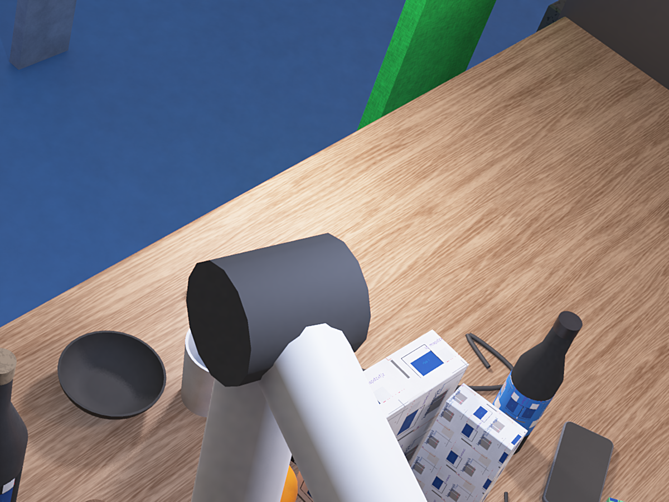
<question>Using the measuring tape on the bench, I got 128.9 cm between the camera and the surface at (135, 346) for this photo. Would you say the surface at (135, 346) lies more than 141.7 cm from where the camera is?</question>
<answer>No</answer>
